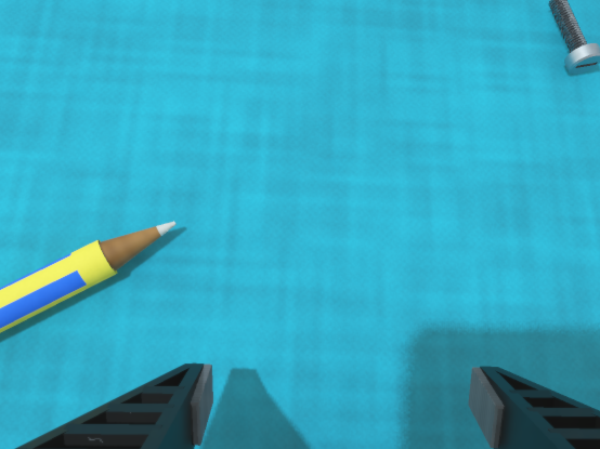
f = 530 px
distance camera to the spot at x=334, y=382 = 0.147 meters
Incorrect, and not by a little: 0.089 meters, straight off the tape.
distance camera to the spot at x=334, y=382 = 0.089 meters
